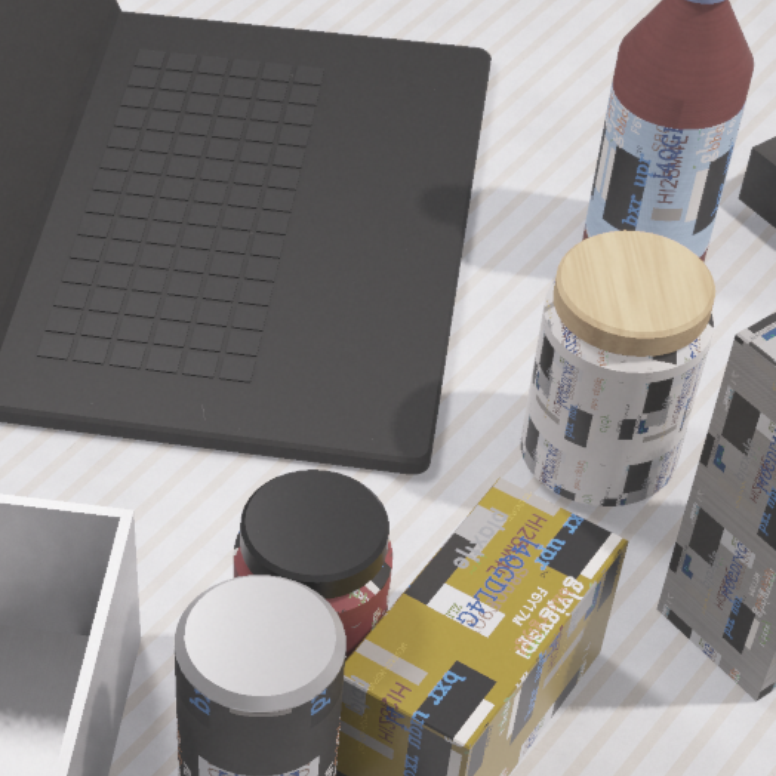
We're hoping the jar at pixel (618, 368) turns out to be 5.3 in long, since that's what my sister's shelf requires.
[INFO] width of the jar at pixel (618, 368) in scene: 2.9 in
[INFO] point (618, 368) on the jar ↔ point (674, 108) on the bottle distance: 6.5 in
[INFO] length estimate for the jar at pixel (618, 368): 5.1 in
